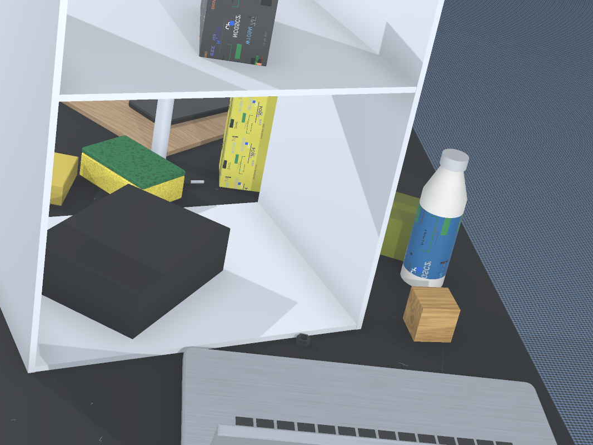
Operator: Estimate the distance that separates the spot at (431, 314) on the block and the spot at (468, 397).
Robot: around 4.3 in
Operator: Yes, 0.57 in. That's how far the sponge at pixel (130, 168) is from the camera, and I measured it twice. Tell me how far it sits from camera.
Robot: About 54.2 in, going by the photo. Is 0.57 in a typo?
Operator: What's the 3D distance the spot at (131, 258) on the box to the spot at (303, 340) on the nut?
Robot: around 7.6 in
